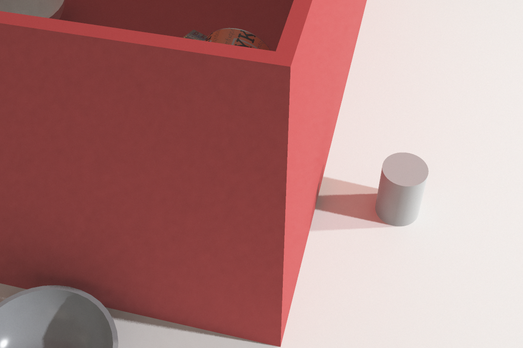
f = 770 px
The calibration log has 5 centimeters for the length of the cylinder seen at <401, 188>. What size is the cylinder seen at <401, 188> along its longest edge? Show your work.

True size ≈ 5.0 cm (as stated)
Answer: 5.0 cm
